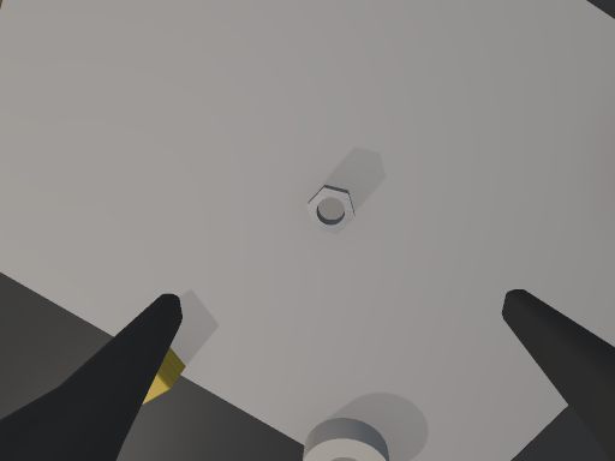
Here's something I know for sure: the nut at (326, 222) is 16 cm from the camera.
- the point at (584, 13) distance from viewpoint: 14 cm
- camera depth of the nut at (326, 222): 16 cm
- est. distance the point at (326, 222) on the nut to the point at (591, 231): 11 cm
